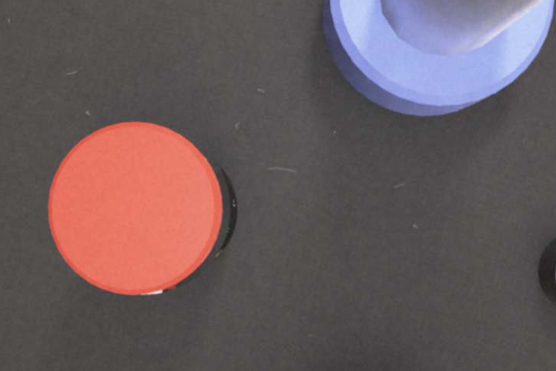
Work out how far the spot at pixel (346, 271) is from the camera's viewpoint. 285 mm
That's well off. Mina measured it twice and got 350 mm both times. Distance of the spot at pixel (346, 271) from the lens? 350 mm
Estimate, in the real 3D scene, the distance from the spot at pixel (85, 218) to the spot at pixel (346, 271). 184 mm
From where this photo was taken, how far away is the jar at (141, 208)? 226 mm
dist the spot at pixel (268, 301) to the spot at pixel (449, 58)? 188 mm
